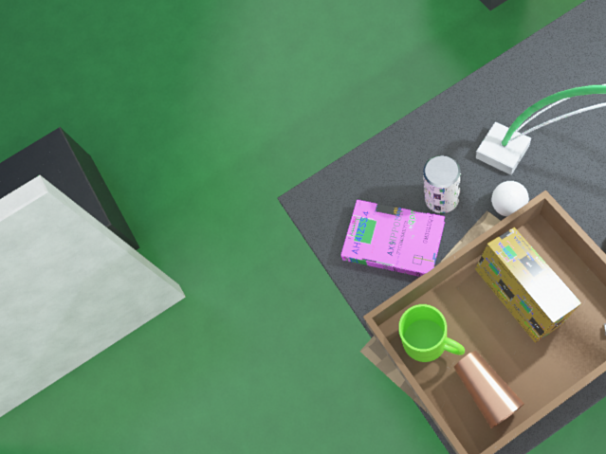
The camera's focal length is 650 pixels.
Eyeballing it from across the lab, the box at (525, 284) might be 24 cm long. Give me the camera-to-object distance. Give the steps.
True size ≈ 17.5 cm
Opposite edges: (491, 242), (560, 325)
Size in the image = √((560 − 491)² + (325 − 242)²) = 108 px
Distance = focal length × true size / size in the image = 650 × 17.5 / 108 = 105.3 cm
